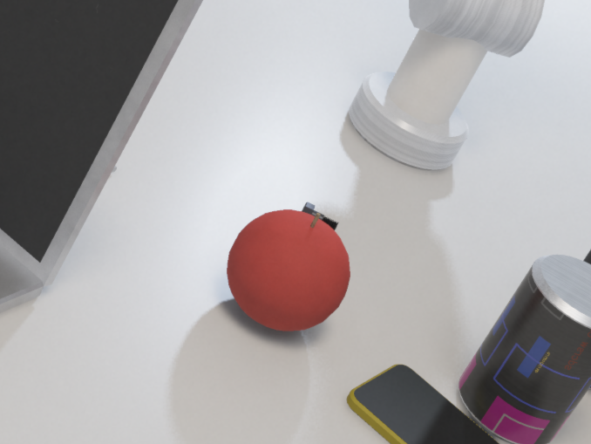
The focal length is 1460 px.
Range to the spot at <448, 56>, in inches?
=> roughly 45.8in
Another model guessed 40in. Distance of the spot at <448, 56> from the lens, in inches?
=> roughly 45.8in
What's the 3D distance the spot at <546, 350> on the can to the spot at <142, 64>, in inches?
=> roughly 12.1in
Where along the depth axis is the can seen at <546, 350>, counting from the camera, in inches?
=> roughly 35.5in
